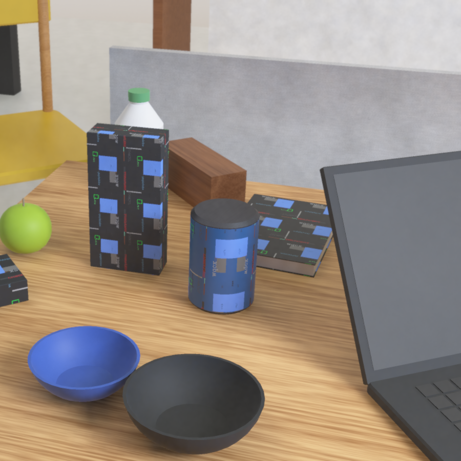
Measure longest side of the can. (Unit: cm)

roughly 12.6 centimetres

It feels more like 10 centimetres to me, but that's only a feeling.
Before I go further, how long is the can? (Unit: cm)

roughly 12.6 centimetres

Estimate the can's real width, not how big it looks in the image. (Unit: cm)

roughly 7.1 centimetres

